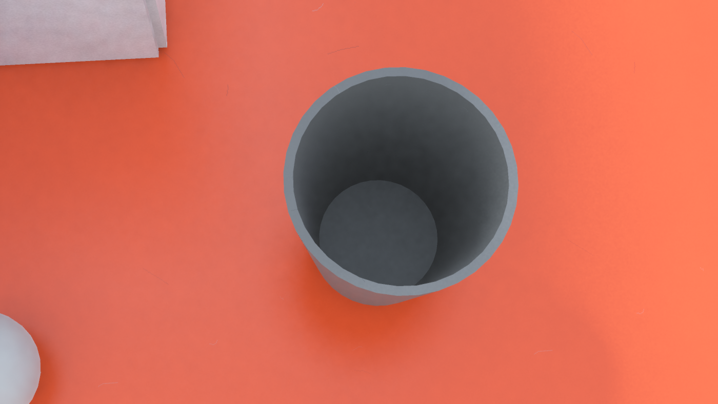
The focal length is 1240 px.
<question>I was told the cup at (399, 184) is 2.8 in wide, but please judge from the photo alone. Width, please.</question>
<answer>approximately 2.9 in</answer>
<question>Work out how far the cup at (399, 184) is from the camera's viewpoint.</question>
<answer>approximately 19 in</answer>
